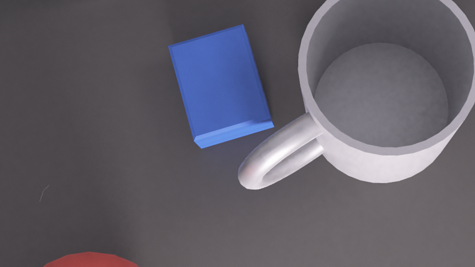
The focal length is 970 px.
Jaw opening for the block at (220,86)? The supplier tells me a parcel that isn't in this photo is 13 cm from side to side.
3.5 cm
